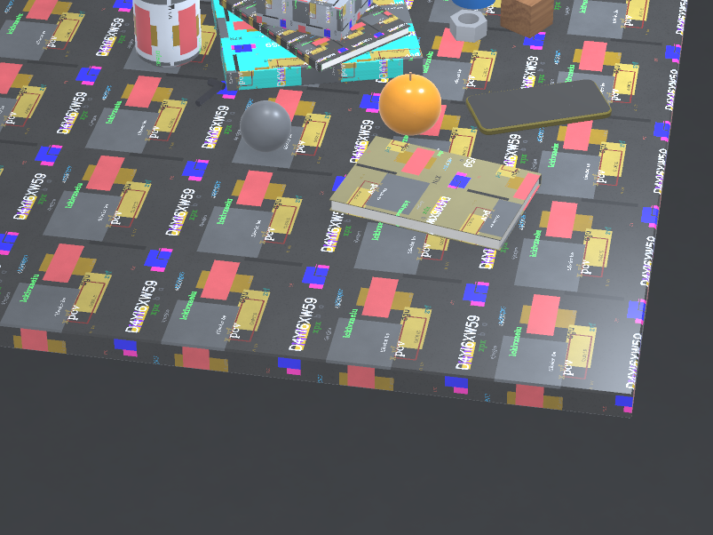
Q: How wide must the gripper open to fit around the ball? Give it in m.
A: Around 0.06 meters, I'd say.
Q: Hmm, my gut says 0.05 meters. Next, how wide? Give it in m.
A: 0.06 meters, roughly.
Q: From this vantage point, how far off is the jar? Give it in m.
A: 2.78 meters or so.
